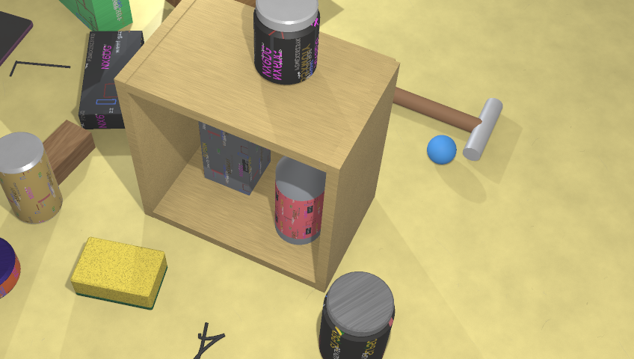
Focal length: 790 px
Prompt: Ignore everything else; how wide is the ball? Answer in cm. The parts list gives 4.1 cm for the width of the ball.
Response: 4.1

